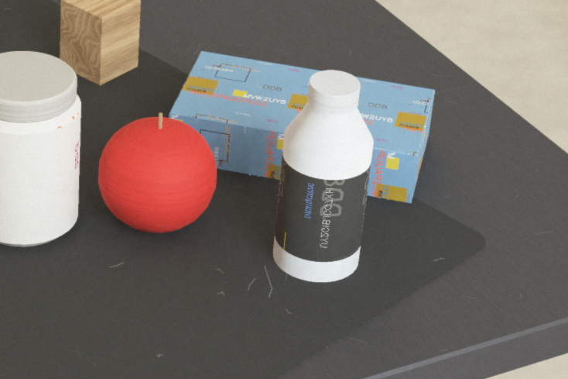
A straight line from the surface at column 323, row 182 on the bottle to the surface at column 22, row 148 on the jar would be 7 inches long.
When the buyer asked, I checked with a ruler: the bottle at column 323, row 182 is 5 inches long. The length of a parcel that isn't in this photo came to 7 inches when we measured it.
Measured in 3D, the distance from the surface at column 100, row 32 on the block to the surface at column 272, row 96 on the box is 5 inches.
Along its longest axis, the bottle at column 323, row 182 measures 5 inches.
